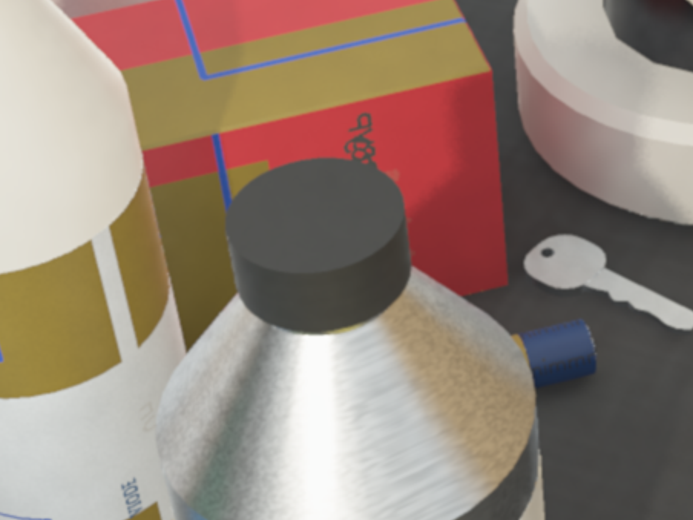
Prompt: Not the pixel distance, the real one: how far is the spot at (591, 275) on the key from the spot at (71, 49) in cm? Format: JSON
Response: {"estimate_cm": 18.4}

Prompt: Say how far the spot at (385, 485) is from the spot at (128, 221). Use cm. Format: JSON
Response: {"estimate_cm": 10.6}

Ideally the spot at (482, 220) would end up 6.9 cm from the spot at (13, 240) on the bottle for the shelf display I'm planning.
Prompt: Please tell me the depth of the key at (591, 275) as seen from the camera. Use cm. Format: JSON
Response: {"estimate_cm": 52.5}

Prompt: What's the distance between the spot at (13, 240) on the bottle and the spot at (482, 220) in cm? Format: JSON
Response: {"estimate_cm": 15.8}

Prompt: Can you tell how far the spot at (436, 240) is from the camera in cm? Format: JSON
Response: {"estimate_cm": 51.3}

